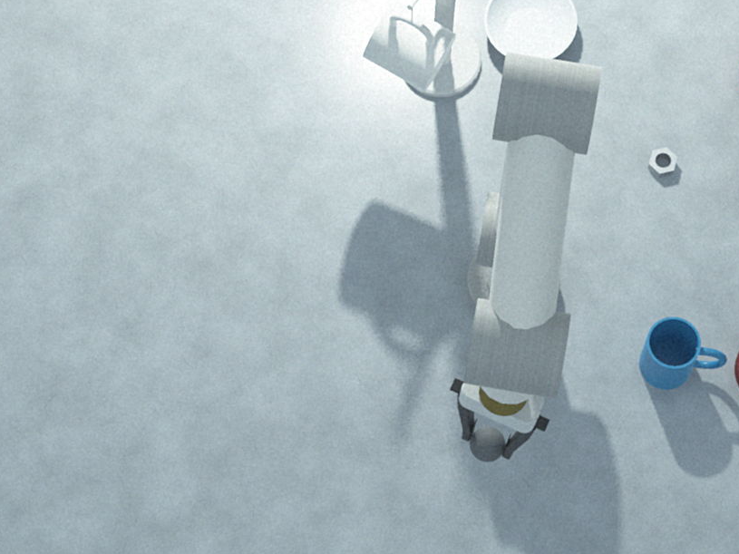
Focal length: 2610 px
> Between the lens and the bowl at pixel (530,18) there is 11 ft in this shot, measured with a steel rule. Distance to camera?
11 ft
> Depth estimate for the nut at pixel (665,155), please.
approx. 10.8 ft
